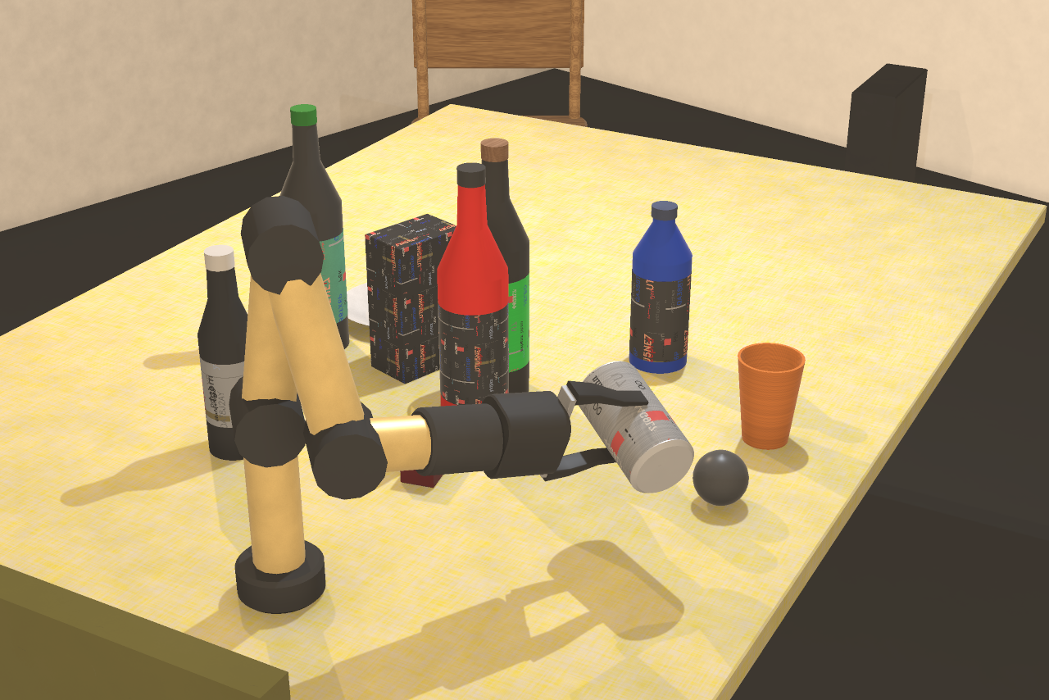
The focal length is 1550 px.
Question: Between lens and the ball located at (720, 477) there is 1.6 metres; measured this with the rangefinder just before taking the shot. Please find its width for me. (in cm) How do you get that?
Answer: Depth = 160.0 cm (as stated)
Opposite edges: (692, 477), (748, 477)
Span in the image = 748 − 692 = 56 px
True span = depth × span in the image / focal length = 160.0 × 56 / 1550 = 5.8 cm
